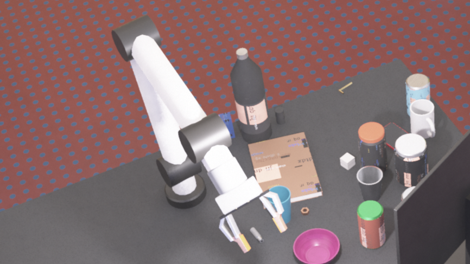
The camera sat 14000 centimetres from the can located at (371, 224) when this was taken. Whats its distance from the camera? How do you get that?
14000 centimetres can't be right, so I'll go by the picture.
Real span ≈ 6.4 cm
Edge pixels: (358, 225), (384, 223)
Span in pixels = √((384 - 358)² + (225 - 223)²) = 26 px
Focal length ≈ 1100 px
Depth = focal length · real span / span in pixels = 1100 · 6.4 / 26 = 270.8 cm
